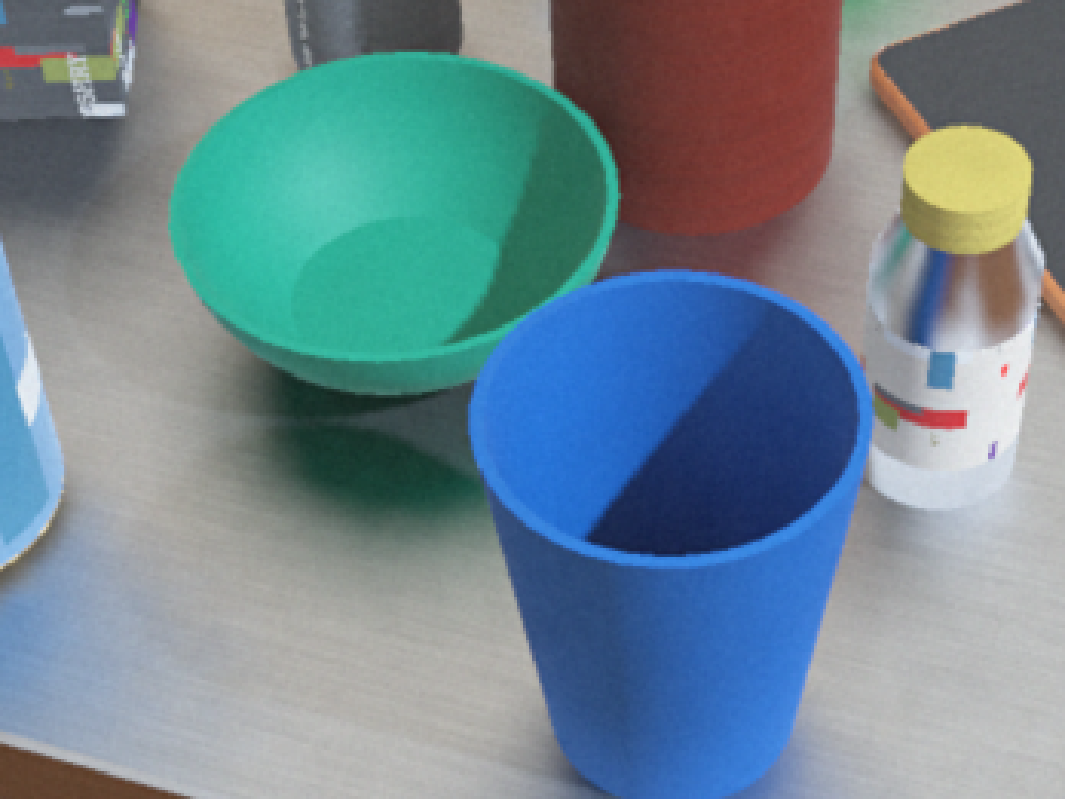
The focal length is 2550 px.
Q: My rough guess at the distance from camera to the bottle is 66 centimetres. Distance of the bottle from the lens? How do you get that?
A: Actual size ≈ 4.0 cm
Edges: (868, 310), (1033, 325)
Size in pixels = √((1033 - 868)² + (325 - 310)²) = 166 px
Distance = focal length · actual size / size in pixels = 2550 · 4.0 / 166 = 61.4 cm
